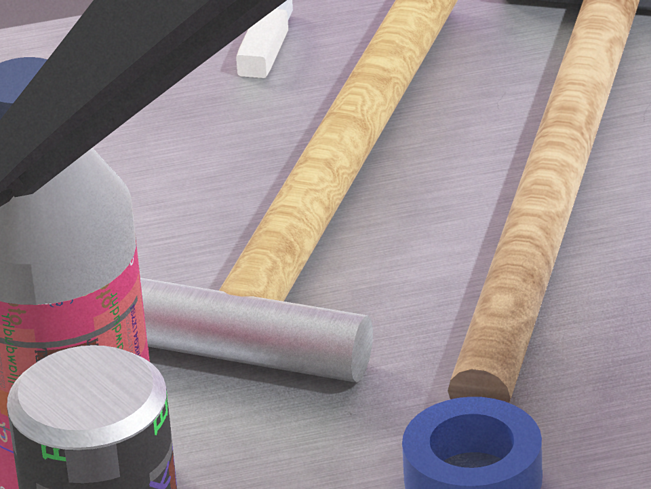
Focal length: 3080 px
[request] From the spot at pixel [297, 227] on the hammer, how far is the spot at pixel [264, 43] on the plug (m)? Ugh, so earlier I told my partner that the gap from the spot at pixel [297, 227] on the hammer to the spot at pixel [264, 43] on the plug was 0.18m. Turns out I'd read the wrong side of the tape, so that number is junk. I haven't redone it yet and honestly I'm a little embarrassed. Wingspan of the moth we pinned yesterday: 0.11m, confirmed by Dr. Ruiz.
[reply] Looks like 0.164m.
